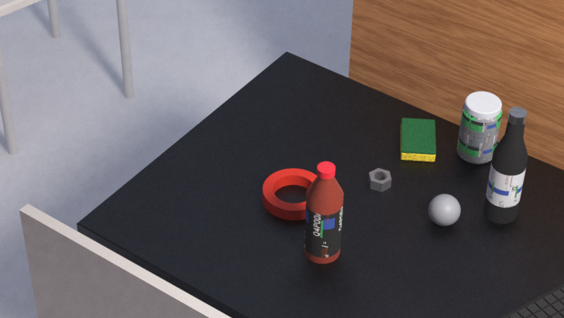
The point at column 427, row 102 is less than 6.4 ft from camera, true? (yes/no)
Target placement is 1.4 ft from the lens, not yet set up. no
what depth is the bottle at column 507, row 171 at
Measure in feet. 6.9 ft or so.
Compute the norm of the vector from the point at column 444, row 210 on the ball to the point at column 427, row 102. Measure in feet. It's about 2.3 ft.
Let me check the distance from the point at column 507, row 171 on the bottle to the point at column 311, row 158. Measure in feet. My estimate is 1.3 ft.
